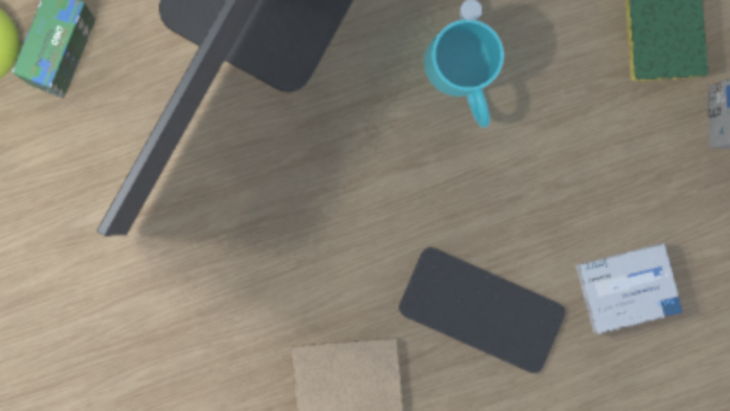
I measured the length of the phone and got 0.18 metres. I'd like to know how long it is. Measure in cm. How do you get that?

Actual size = 18.0 cm (from the question)
Answer: 18.0 cm
